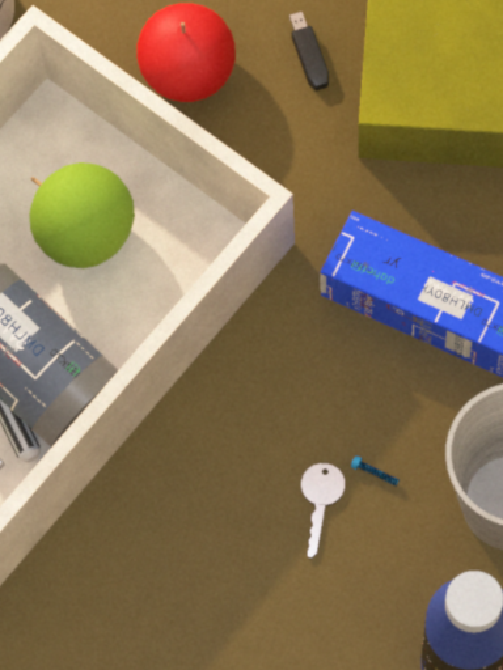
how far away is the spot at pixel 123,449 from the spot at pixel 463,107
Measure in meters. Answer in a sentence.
The vector from the spot at pixel 463,107 to the spot at pixel 123,449 has a length of 0.29 meters.
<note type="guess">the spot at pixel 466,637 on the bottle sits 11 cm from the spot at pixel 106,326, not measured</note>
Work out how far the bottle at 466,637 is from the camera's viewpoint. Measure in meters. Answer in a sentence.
In camera coordinates, the bottle at 466,637 has a depth of 1.37 meters.
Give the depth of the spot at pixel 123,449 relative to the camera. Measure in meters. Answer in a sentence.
The distance from the camera to the spot at pixel 123,449 is 1.55 meters.
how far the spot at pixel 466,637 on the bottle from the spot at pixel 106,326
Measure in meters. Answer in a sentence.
A straight line from the spot at pixel 466,637 on the bottle to the spot at pixel 106,326 would be 0.33 meters long.
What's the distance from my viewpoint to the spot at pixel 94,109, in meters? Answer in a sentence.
Along the camera's viewing axis, the spot at pixel 94,109 is 1.61 meters out.
